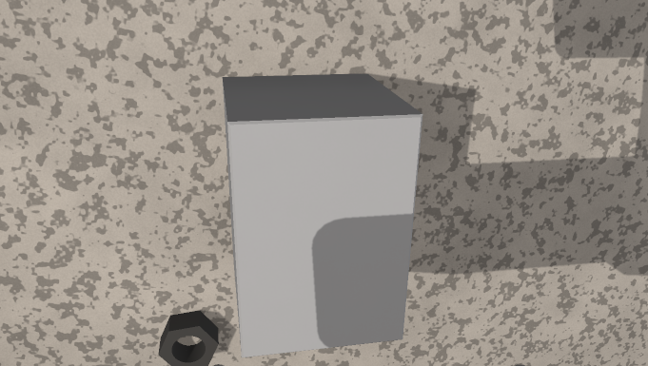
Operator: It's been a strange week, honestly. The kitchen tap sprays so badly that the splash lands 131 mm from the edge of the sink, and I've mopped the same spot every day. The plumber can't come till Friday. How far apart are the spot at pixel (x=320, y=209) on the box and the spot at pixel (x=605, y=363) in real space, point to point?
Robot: 267 mm.
